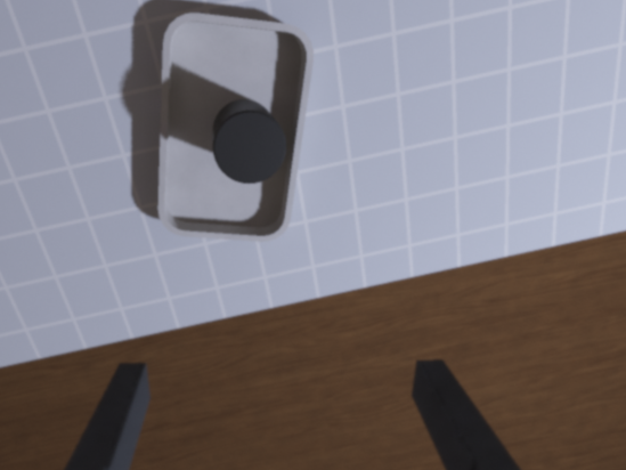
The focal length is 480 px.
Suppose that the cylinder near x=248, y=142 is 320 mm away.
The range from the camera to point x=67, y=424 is 1536 mm.
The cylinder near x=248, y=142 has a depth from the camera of 320 mm.
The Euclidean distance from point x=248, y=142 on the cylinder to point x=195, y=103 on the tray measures 77 mm.
